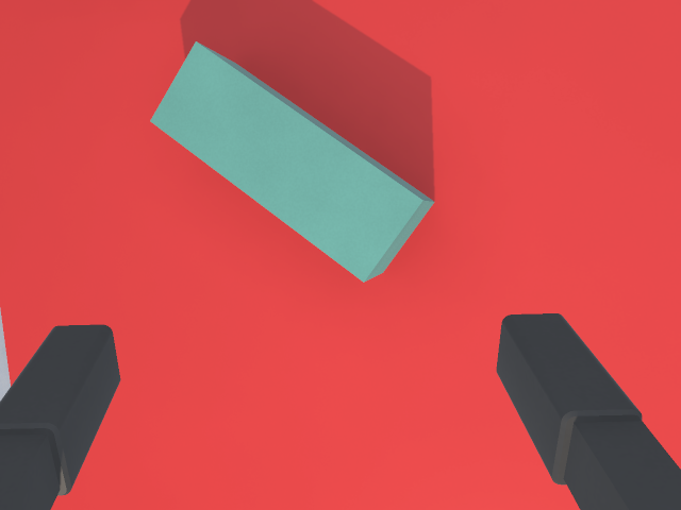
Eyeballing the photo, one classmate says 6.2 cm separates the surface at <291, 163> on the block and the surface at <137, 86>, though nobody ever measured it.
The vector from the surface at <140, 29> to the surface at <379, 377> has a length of 16.5 cm.
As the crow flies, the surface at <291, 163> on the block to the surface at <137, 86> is 9 cm.
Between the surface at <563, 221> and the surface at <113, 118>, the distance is 17.7 cm.
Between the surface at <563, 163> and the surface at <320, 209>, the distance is 8.1 cm.
